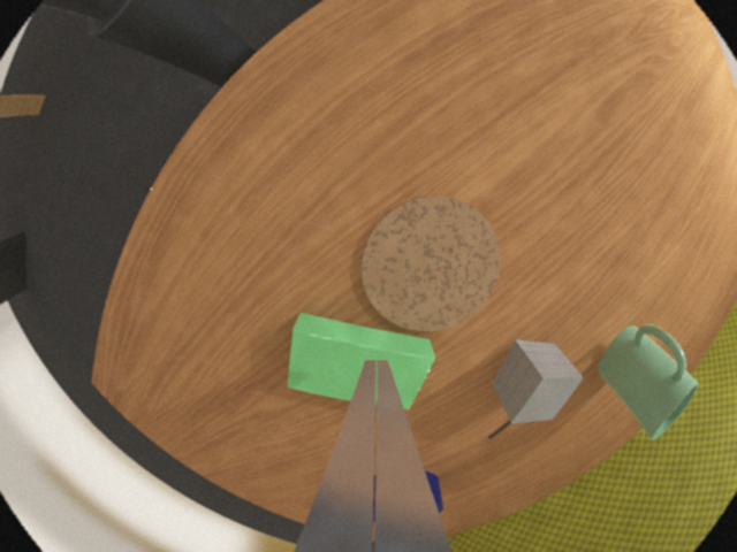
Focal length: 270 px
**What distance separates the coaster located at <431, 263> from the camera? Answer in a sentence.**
The coaster located at <431, 263> has a depth from the camera of 0.166 m.

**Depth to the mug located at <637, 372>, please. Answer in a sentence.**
The mug located at <637, 372> sits 0.154 m from the camera.

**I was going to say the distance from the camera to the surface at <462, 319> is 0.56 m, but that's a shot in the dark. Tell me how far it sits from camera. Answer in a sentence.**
The z-distance from the camera to the surface at <462, 319> is 0.181 m.

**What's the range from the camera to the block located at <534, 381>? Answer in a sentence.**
In camera coordinates, the block located at <534, 381> has a depth of 0.156 m.

